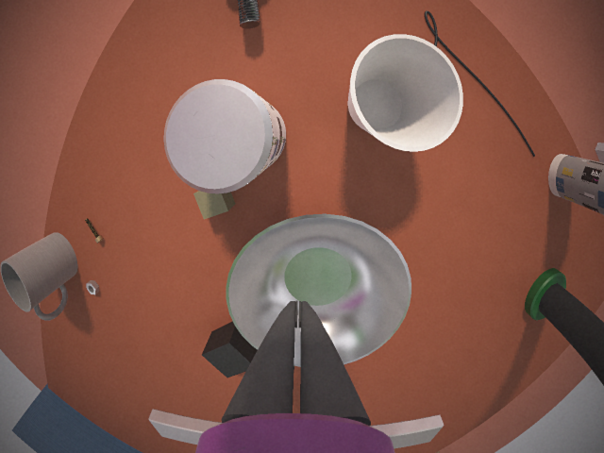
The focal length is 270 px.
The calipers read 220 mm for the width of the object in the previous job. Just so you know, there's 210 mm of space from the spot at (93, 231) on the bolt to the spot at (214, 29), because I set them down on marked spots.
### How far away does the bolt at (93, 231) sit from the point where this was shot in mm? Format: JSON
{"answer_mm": 210}

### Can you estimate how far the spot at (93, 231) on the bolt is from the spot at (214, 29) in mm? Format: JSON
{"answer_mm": 210}

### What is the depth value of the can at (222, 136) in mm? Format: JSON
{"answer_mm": 112}

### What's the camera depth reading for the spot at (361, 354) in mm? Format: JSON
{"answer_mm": 201}

